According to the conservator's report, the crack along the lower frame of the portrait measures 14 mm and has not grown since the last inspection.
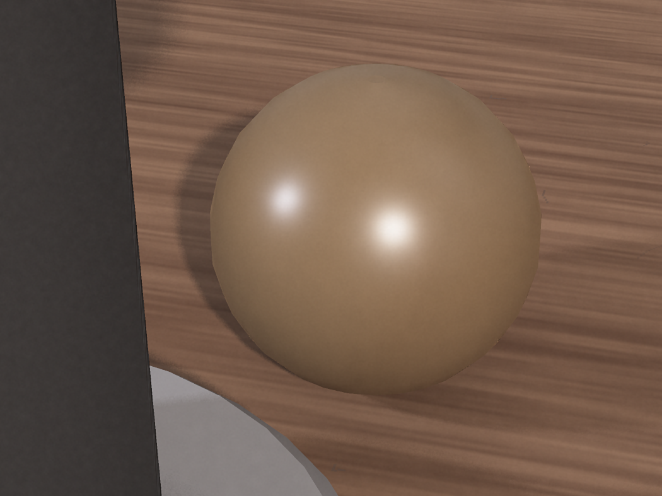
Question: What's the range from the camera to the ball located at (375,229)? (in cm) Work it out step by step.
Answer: Actual size ≈ 6.4 cm
Edges: (210, 229), (540, 229)
Size in the image = 540 − 210 = 330 px
Focal length ≈ 1490 px
Distance = focal length × actual size ÷ size in the image = 1490 × 6.4 ÷ 330 = 28.9 cm
